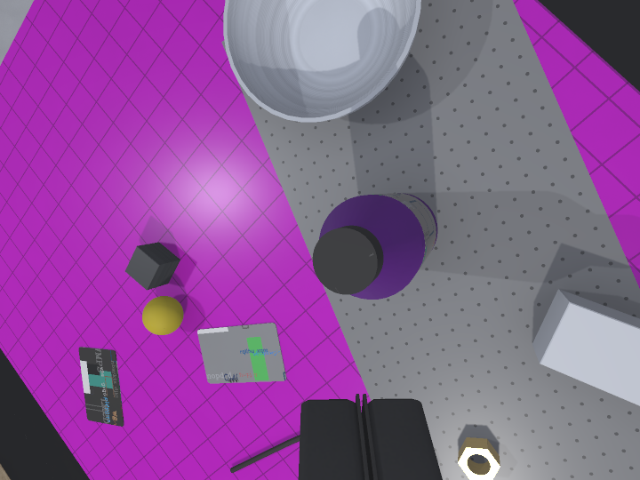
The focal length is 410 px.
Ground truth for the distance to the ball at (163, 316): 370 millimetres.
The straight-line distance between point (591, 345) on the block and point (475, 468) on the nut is 135 millimetres.
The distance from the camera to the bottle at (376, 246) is 181 millimetres.
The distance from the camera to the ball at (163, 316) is 370 millimetres.
